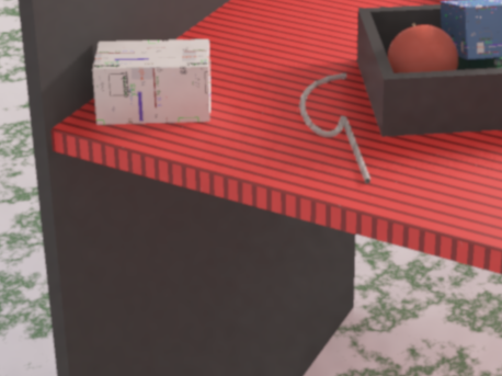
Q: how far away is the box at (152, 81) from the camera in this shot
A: 1.43 m
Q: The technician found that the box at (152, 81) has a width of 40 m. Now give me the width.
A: 40 m can't be right. It looks like about 0.13 m.
